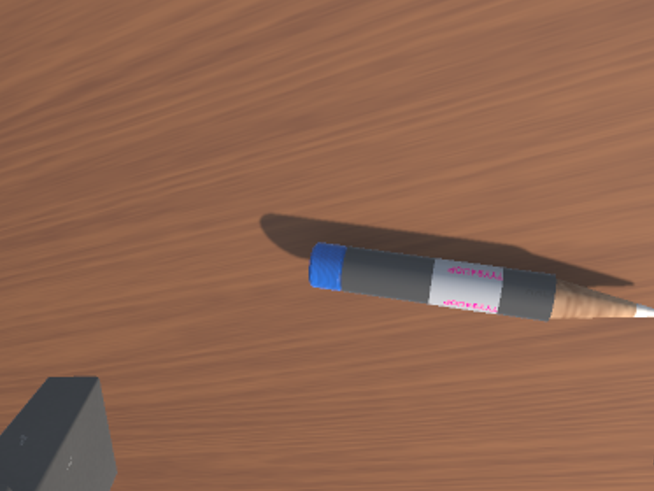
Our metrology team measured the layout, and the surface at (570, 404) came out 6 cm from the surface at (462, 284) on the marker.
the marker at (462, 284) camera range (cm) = 17
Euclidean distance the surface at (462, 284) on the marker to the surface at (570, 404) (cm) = 6
